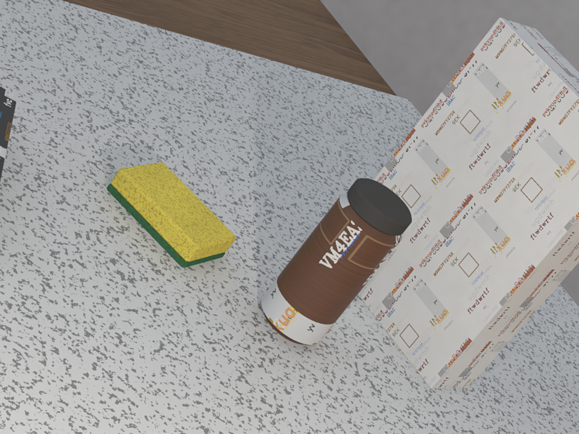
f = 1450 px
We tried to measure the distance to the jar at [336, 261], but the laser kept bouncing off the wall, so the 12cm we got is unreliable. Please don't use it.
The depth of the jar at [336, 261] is 116cm.
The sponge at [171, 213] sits 120cm from the camera.
